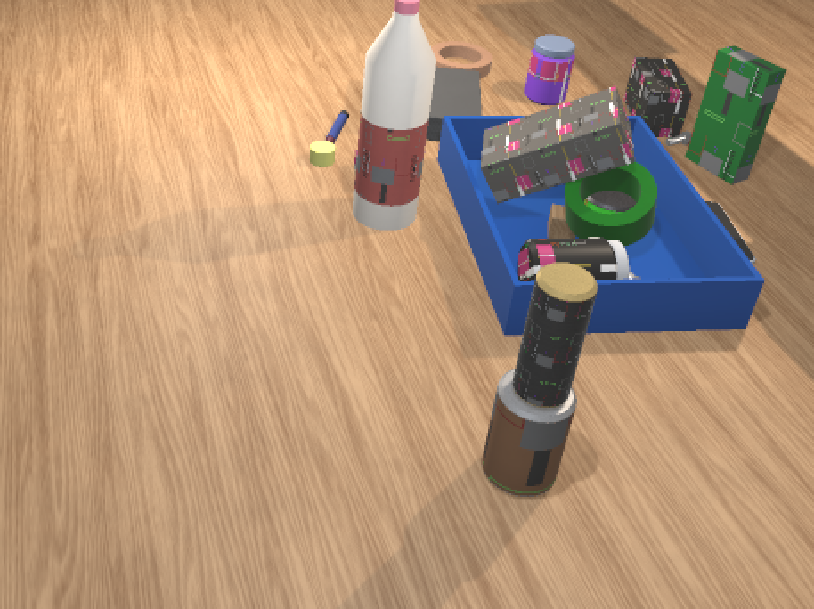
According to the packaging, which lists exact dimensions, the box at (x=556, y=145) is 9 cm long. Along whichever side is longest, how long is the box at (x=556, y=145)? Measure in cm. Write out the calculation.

True size = 9.0 cm (your figure)
Answer: 9.0 cm
